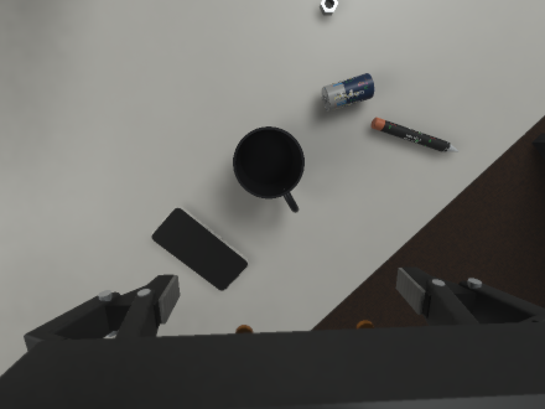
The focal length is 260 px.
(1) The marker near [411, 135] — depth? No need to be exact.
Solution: 15 inches
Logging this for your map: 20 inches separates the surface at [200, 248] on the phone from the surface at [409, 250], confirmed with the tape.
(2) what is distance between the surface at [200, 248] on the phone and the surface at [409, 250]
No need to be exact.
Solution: 20 inches
